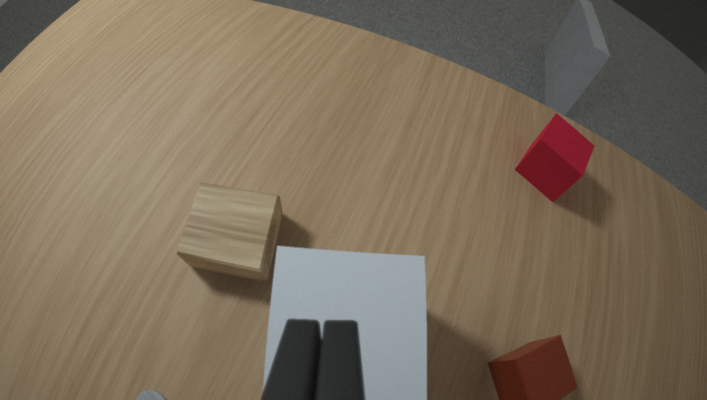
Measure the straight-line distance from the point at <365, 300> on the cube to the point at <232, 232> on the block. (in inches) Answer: 3.1 inches.
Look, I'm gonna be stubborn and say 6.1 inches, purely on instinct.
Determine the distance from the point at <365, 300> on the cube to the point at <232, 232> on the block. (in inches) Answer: 3.1 inches.
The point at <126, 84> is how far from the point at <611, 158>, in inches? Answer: 16.9 inches.
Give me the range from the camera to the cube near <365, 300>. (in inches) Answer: 4.7 inches.
